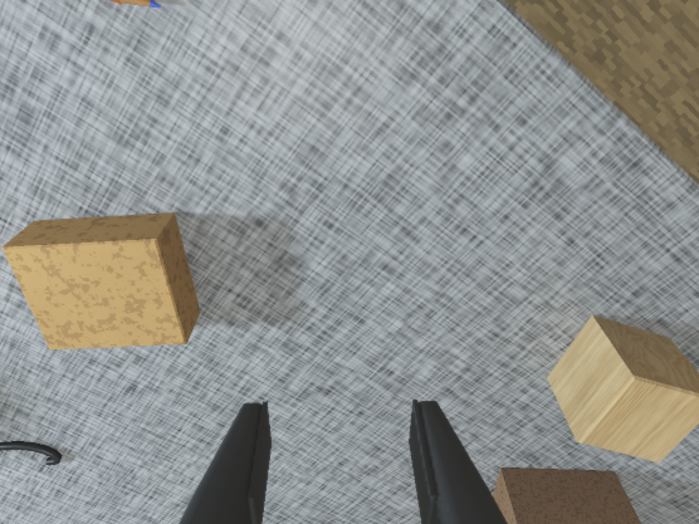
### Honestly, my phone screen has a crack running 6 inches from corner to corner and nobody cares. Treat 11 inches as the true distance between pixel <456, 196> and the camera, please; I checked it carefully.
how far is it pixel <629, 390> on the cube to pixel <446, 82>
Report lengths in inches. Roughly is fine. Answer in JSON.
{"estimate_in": 7}

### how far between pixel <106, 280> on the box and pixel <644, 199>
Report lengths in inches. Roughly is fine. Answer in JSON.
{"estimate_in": 12}

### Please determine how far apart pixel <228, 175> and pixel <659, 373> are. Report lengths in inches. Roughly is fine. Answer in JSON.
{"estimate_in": 10}

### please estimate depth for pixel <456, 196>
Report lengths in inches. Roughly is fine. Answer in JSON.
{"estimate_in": 11}

